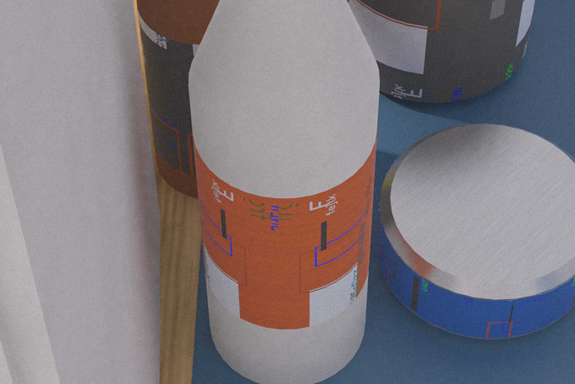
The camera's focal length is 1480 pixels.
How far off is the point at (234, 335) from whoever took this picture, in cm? Seen from the camera, the point at (234, 335) lies at a depth of 53.8cm.
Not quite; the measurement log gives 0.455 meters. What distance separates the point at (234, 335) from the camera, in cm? The z-distance from the camera to the point at (234, 335) is 45.5cm.
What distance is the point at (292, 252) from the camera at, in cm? Relative to the camera, the point at (292, 252) sits at a depth of 41.1cm.
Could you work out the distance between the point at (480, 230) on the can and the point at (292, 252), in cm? The segment joining the point at (480, 230) on the can and the point at (292, 252) has a length of 8.4cm.
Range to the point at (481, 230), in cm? Relative to the camera, the point at (481, 230) sits at a depth of 46.9cm.
